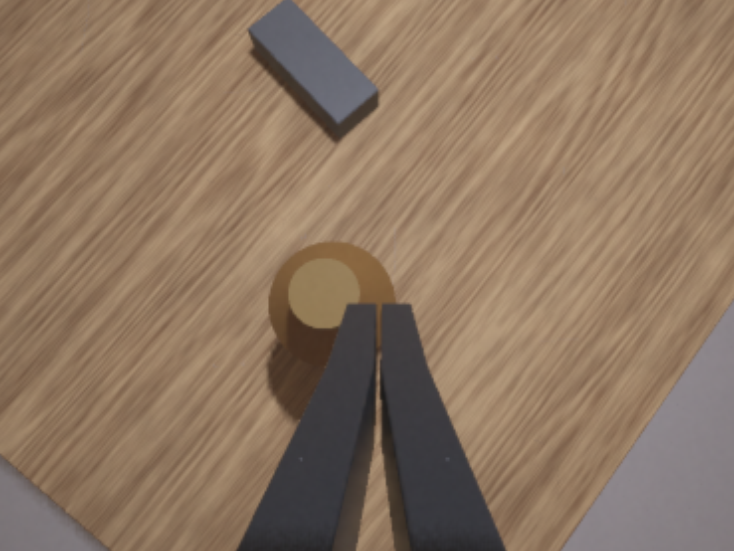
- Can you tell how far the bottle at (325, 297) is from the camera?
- 20.7 centimetres
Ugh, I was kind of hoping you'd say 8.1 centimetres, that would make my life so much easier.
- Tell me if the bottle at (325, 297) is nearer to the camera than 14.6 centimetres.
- no
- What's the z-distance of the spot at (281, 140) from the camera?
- 37 centimetres
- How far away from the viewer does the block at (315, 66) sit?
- 35.1 centimetres
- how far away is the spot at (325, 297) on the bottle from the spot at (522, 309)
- 19.1 centimetres
